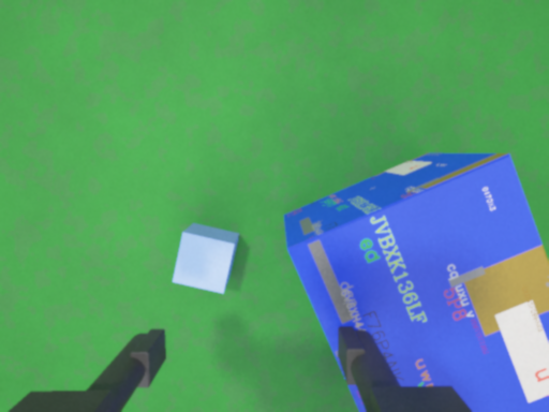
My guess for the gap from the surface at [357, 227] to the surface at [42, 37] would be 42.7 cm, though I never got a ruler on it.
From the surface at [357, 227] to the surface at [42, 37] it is 21.8 cm.
